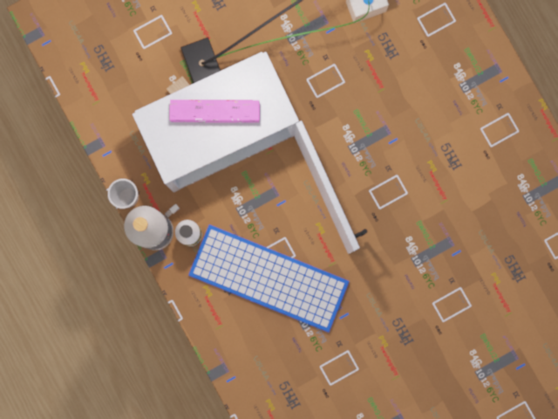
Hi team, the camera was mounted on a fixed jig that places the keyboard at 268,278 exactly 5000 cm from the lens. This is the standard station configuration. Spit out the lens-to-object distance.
That 5000 cm doesn't fit this picture. I'd estimate 283 cm.
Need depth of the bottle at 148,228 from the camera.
257 cm
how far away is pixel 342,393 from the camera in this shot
283 cm
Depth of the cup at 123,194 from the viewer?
286 cm
